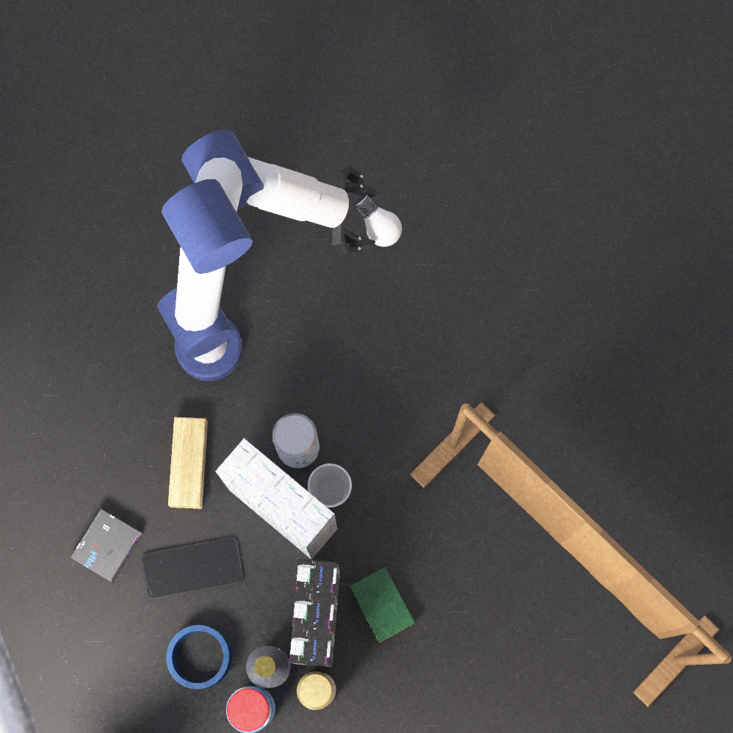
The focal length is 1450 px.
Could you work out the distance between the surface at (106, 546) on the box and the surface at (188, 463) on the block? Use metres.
approx. 0.17 meters
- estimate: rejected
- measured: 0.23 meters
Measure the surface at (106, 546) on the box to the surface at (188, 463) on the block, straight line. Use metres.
0.23 meters
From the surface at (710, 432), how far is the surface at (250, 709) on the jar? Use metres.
approx. 1.09 meters
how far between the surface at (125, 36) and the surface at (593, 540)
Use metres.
approx. 1.52 meters
